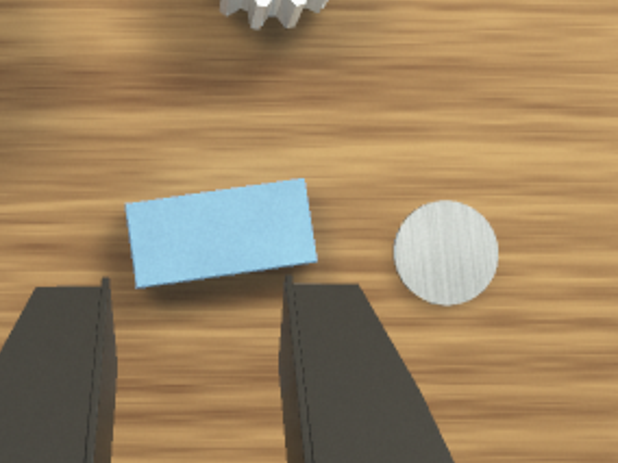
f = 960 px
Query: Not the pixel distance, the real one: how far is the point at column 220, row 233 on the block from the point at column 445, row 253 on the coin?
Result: 5.5 cm
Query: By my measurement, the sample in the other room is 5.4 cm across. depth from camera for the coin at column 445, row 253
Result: 23.4 cm
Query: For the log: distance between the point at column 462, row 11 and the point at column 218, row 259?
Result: 8.6 cm
